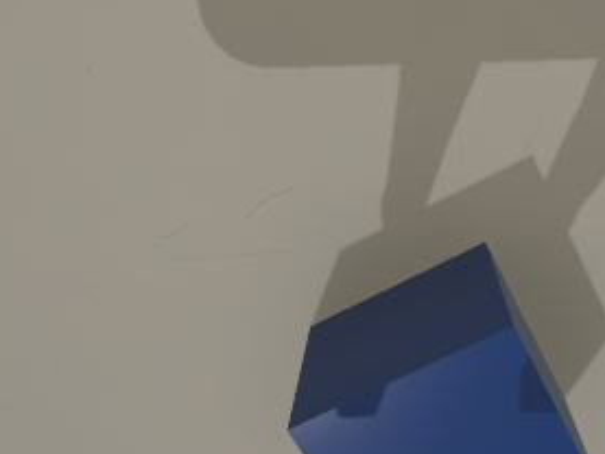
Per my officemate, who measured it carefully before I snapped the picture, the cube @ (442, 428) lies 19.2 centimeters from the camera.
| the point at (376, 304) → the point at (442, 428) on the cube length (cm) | 5.6 |
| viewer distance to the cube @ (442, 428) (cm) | 19.2 |
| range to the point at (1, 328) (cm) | 26.4 |
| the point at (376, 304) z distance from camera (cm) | 24 |
